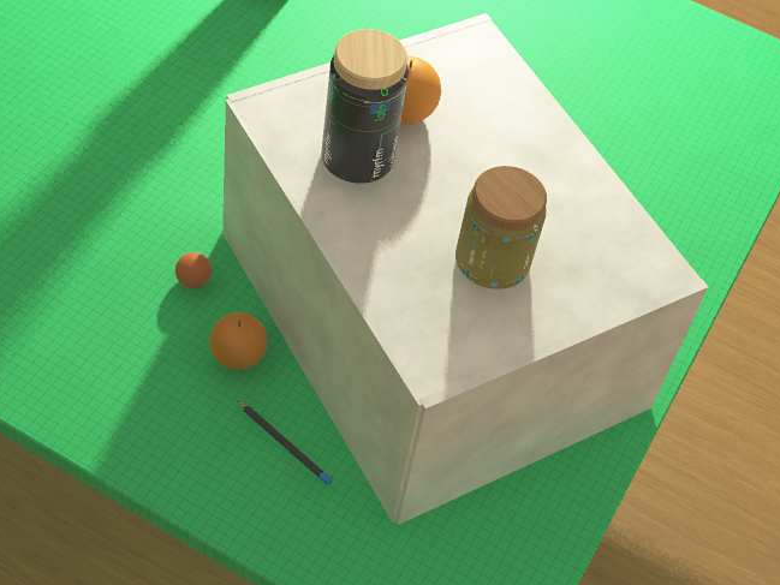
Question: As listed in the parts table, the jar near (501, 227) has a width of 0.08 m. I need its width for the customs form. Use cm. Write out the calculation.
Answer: Real size = 8.0 cm, as given
So the width is 8.0 cm.
